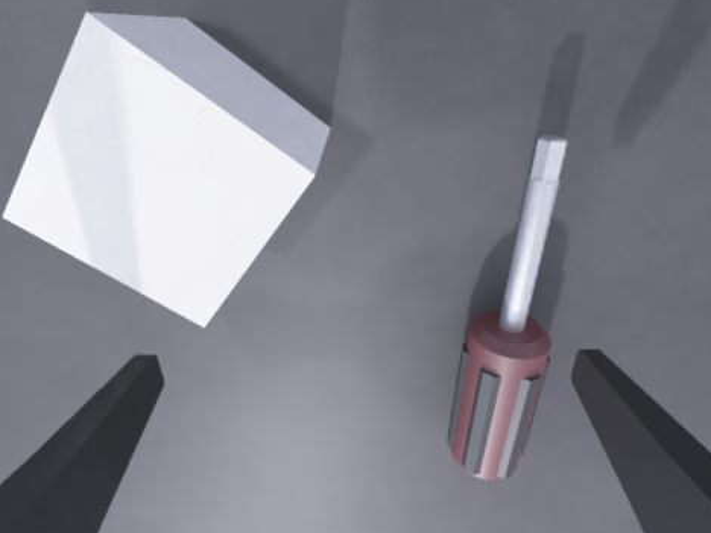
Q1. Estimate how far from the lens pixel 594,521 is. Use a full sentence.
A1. Seen from the camera, pixel 594,521 lies at a depth of 19.6 centimeters.

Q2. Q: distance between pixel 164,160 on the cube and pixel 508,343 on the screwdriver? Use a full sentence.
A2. The vector from pixel 164,160 on the cube to pixel 508,343 on the screwdriver has a length of 9.8 centimeters.

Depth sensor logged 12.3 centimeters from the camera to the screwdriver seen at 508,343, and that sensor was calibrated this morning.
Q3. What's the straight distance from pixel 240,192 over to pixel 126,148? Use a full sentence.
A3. As the crow flies, pixel 240,192 to pixel 126,148 is 2 centimeters.

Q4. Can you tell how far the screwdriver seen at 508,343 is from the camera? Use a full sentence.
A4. The distance between the lens and the screwdriver seen at 508,343 is 12.3 centimeters.

